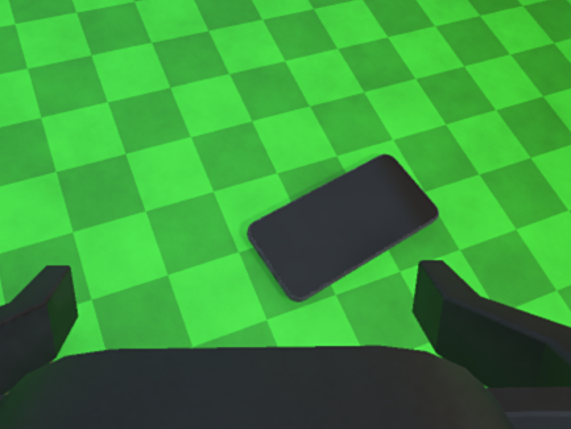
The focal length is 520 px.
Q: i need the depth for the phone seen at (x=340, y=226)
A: 41.5 cm
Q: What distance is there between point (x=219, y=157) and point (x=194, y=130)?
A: 3.5 cm
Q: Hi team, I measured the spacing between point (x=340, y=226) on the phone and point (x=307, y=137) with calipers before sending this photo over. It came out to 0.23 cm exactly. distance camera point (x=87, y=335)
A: 34.9 cm
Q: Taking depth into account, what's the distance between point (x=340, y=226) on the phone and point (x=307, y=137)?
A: That 0.23 cm doesn't fit this picture. I'd estimate 9.3 cm.
